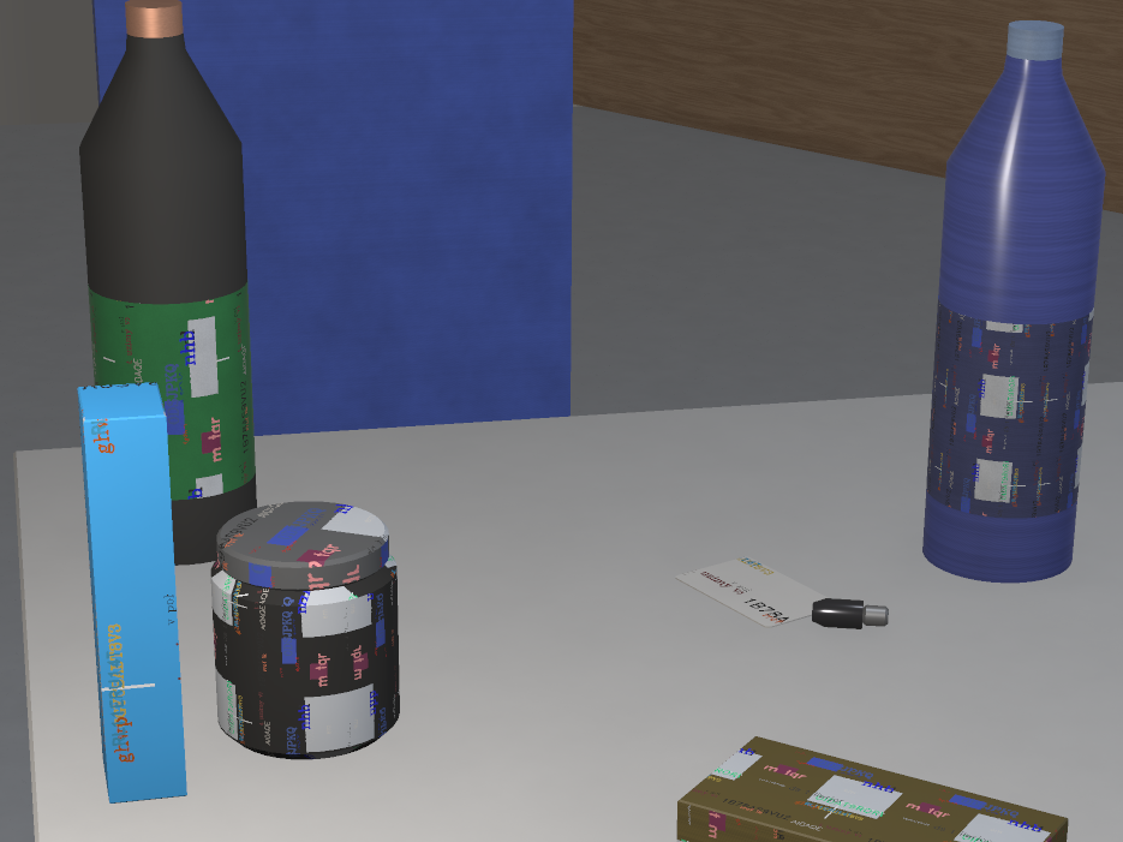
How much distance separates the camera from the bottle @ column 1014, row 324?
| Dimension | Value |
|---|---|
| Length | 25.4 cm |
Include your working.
Actual size = 25.4 cm, as given
Opposite edges: (994, 582), (1037, 20)
Size in the image = √((1037 − 994)² + (582 − 20)²) = 564 px
Focal length ≈ 2610 px
Depth = focal length × actual size ÷ size in the image = 2610 × 25.4 ÷ 564 = 117.5 cm
